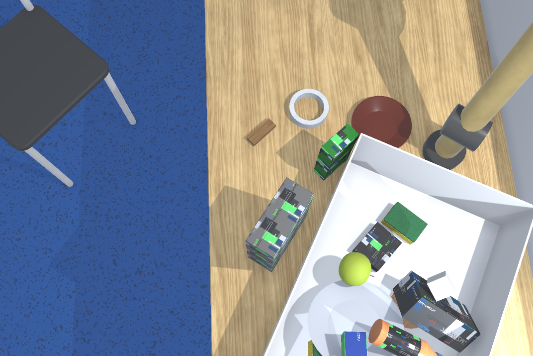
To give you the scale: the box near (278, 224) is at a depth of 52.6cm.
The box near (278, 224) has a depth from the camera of 52.6cm.
